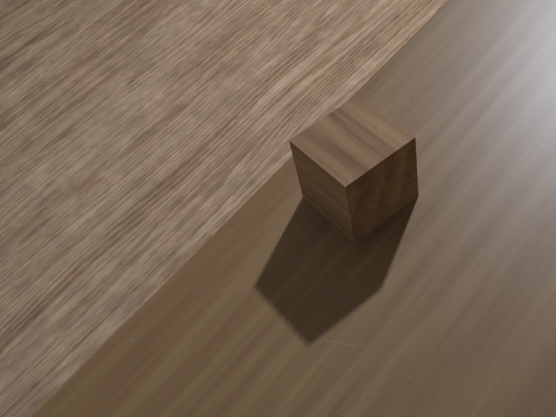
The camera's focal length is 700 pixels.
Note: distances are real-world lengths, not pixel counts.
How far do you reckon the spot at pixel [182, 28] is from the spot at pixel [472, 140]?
roughly 62.2 in
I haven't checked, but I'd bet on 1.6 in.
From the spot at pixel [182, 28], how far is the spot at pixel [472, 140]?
roughly 62.2 in
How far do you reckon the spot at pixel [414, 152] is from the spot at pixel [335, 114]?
roughly 1.1 in
